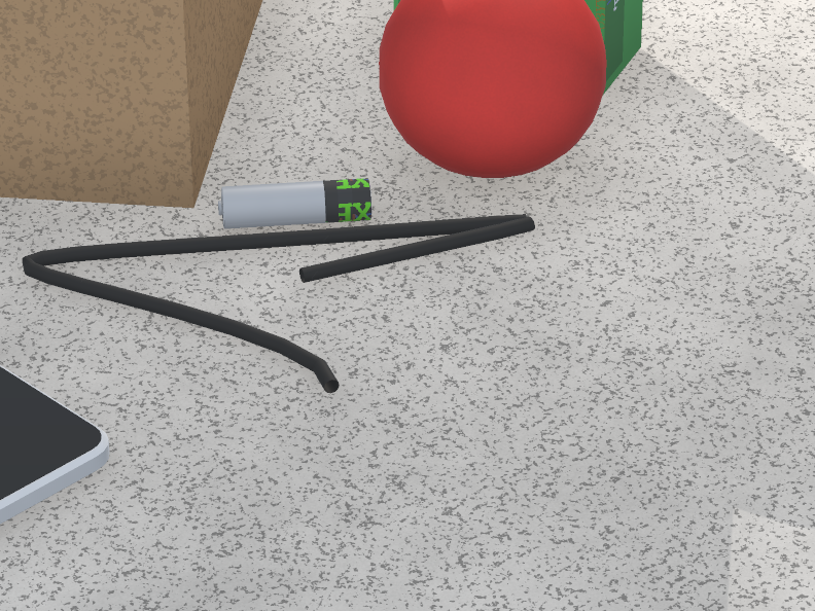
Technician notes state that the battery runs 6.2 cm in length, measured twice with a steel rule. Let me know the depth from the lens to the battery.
Depth: 129.5 cm.
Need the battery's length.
6.2 cm, going by the figure you gave.
